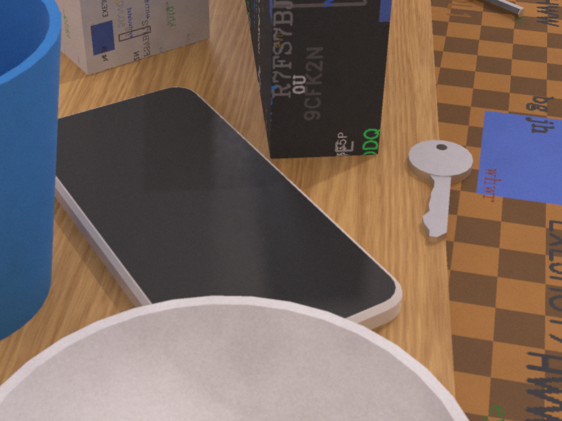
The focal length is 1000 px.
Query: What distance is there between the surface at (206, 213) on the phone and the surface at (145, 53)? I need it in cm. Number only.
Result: 12.1
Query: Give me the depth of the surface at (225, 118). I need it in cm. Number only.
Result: 37.8
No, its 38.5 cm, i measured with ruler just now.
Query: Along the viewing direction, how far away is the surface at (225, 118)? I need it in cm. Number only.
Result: 38.5
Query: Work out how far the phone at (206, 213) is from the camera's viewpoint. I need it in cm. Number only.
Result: 32.3
